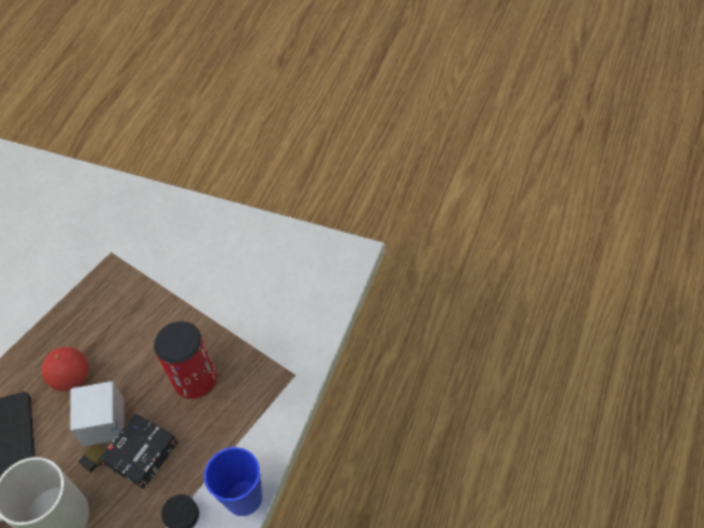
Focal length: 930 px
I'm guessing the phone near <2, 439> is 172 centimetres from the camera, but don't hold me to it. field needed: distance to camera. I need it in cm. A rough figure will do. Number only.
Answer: 135
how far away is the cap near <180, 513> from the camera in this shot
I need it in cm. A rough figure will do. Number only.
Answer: 126
